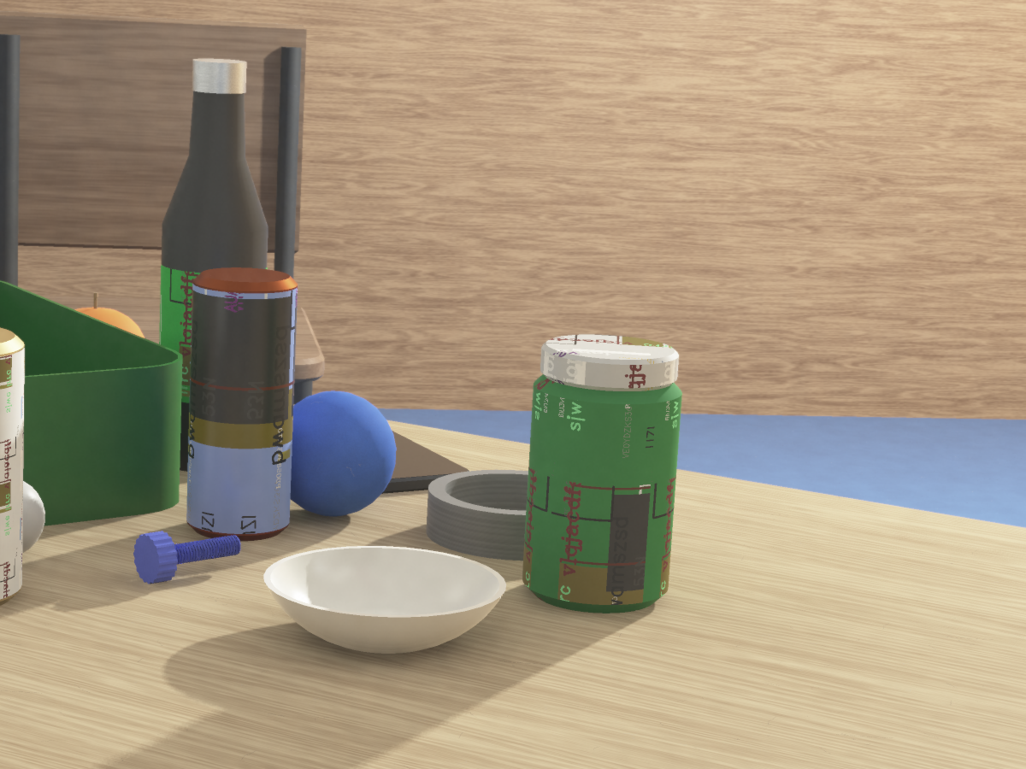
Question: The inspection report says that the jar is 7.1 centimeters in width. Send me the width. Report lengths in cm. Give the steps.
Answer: Actual size = 7.1 cm (given)
No estimate is needed, so the answer is 7.1 cm.
